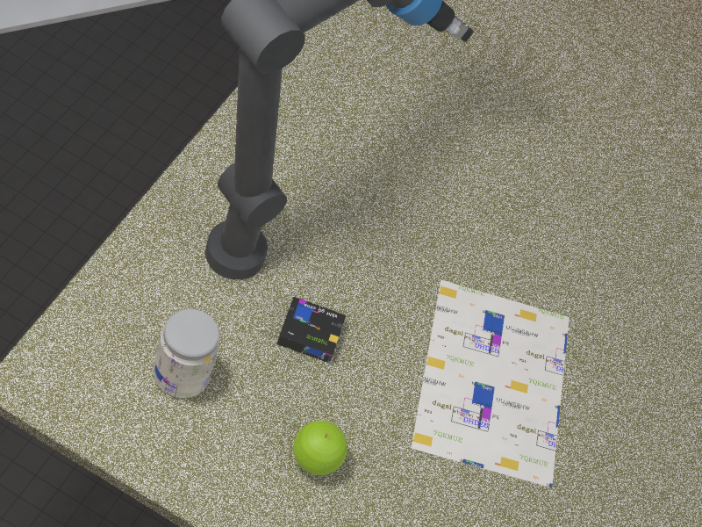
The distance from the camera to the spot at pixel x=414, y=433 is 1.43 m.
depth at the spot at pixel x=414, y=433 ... 1.43 m.
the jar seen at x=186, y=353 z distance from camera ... 1.31 m.
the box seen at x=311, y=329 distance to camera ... 1.45 m.
